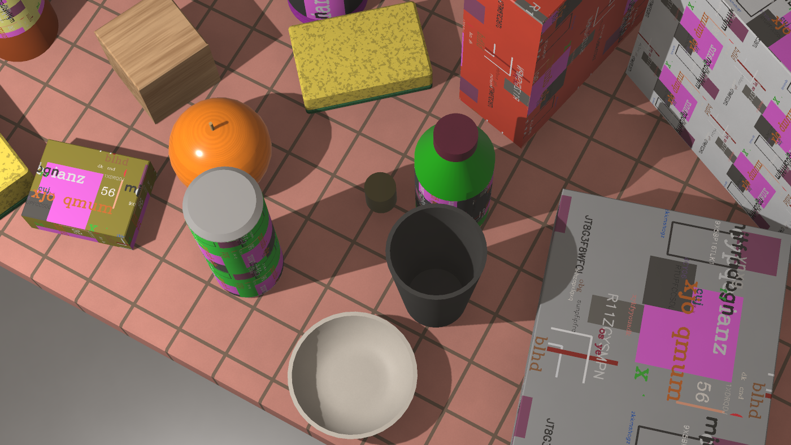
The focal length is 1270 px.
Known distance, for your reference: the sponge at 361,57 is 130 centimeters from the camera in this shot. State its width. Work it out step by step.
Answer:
Depth = 130.0 cm, as given
Opposite edges: (352, 13), (371, 100)
Size in the image = sqrt((371 - 352)^2 + (100 - 13)^2) = 89 px
Real size = depth * size in the image / focal length = 130.0 * 89 / 1270 = 9.1 cm
